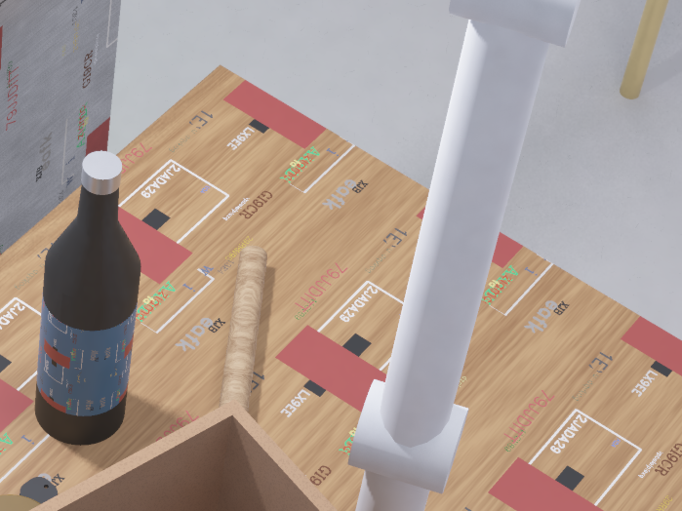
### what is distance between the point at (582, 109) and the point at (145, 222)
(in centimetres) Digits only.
123

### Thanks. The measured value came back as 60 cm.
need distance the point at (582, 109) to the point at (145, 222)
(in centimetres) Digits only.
60

